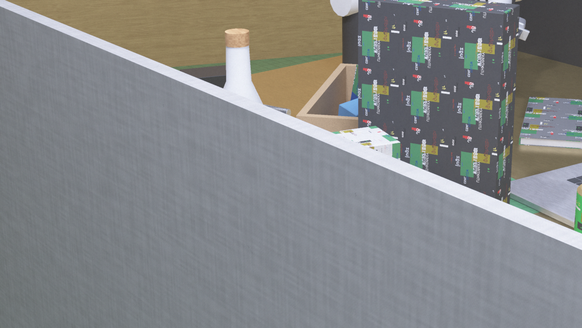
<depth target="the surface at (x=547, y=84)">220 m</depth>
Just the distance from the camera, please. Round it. I think there's been a mix-up: it looks like 220 cm, not 220 m.
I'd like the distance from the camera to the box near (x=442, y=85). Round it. Approximately 144 cm.
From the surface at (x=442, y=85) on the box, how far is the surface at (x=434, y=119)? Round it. Estimated: 5 cm.
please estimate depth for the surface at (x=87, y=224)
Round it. Looks like 138 cm.
